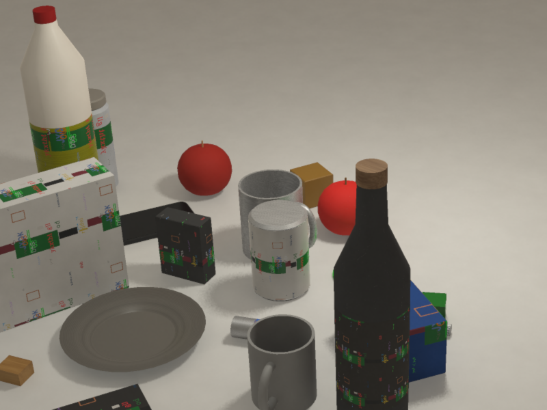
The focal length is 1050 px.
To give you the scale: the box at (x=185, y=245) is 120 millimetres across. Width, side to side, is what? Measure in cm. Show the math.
Actual size ~ 12.0 cm (your figure)
There's nothing to calculate: the width is 12.0 cm.
